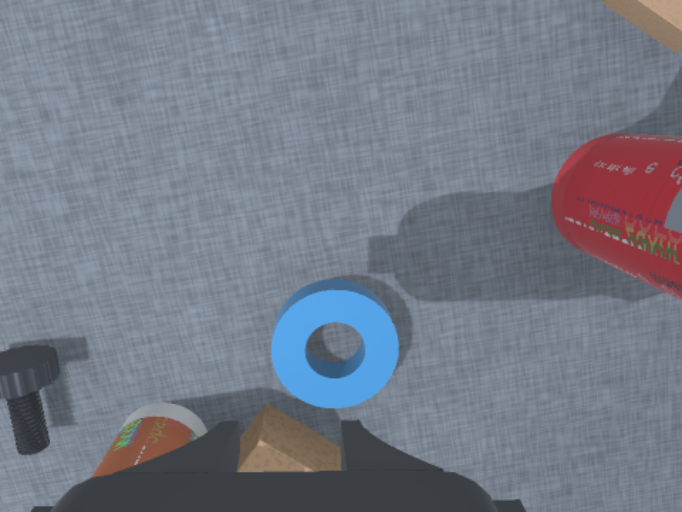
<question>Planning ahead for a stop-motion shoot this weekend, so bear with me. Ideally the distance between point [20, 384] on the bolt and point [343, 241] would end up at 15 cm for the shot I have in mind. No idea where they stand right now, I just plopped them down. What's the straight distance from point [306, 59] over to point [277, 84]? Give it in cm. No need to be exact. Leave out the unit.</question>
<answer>2</answer>
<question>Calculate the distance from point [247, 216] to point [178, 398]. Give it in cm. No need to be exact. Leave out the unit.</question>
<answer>11</answer>
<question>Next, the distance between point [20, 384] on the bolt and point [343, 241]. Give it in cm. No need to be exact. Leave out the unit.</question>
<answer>18</answer>
